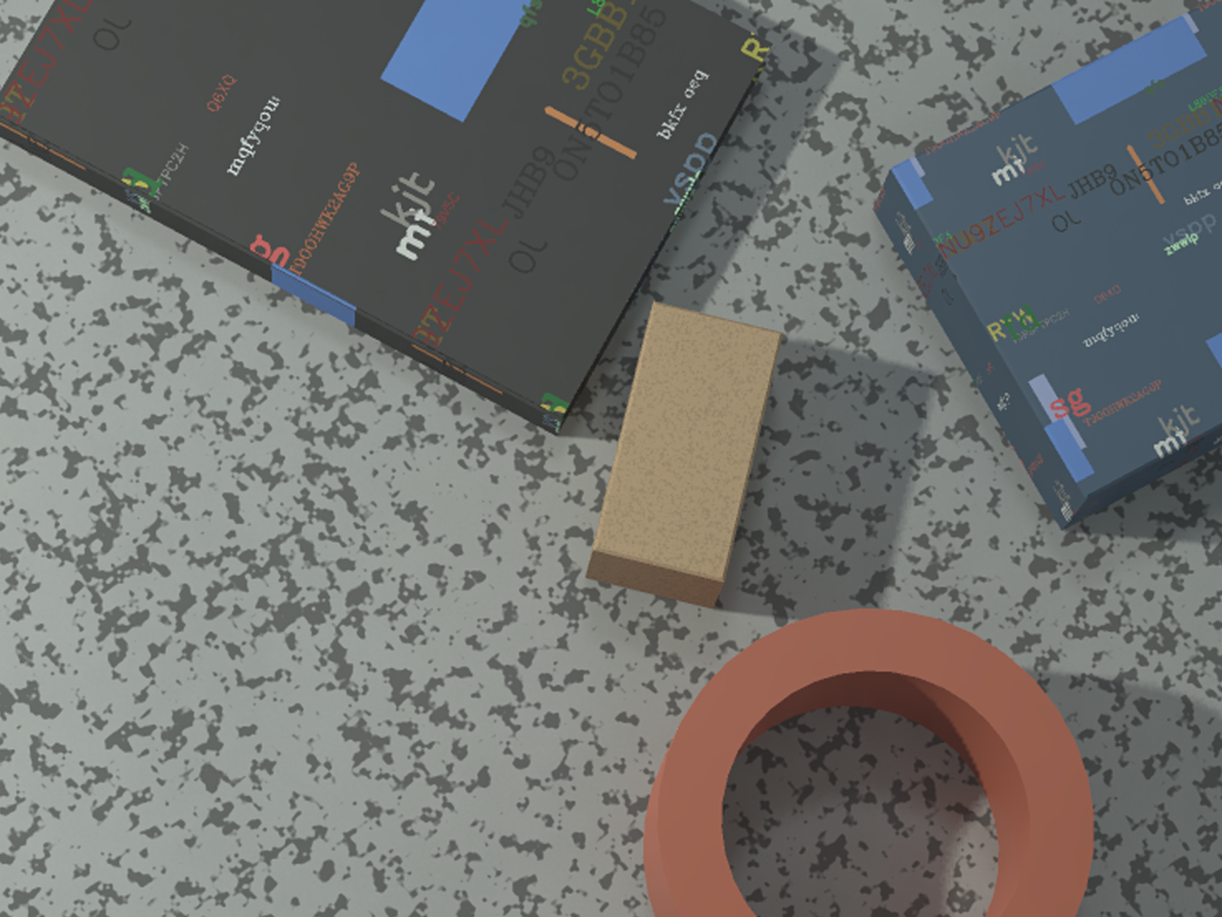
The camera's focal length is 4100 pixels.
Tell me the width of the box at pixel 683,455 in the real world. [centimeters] That'd be about 3.4 cm.
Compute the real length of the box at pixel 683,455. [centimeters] Roughly 7.2 cm at its longest.
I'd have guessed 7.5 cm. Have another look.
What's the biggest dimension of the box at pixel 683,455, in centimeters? Somewhere around 7.2 cm.
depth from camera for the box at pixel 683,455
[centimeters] Looks like 103.9 cm.
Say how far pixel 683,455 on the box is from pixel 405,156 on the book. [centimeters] Straight line: 11.1 cm.
